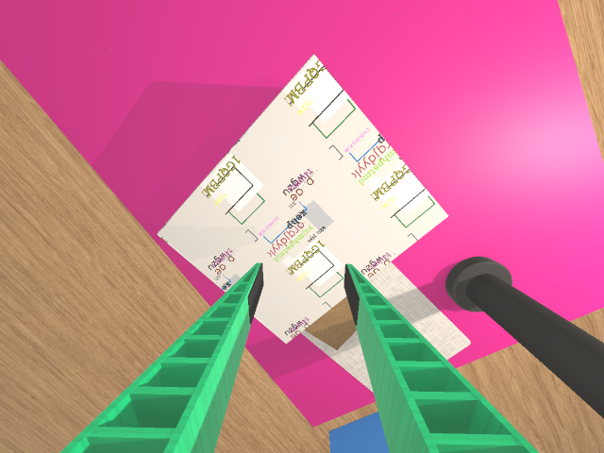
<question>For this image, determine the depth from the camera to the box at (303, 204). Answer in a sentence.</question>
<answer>I'd estimate 23.9 centimeters.</answer>
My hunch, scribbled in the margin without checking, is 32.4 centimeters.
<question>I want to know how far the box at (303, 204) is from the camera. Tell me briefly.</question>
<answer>23.9 centimeters or so.</answer>
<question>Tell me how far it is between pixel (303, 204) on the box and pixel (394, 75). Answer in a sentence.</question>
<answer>They're about 21.6 centimeters apart.</answer>
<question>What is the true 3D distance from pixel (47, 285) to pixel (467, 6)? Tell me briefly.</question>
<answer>approx 190 centimeters</answer>
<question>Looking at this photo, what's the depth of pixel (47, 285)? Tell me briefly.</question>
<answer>118.9 centimeters.</answer>
